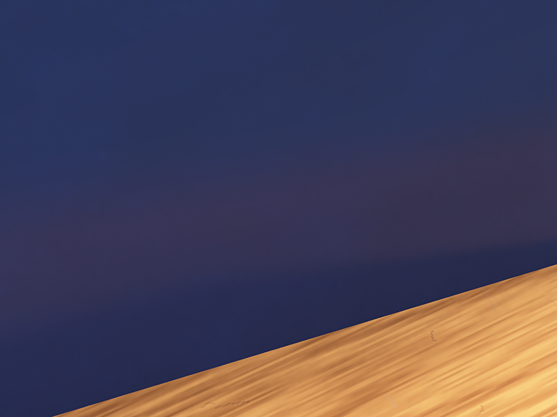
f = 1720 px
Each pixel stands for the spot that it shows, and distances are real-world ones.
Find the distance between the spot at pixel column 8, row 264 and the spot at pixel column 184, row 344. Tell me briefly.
Around 8.8 centimeters.

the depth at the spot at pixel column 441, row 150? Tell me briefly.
About 60.3 centimeters.

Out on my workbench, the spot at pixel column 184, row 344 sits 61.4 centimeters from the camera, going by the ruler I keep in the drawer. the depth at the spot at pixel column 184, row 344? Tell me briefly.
61.4 centimeters from the camera.

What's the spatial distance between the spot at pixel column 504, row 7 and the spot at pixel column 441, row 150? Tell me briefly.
Straight line: 6 centimeters.

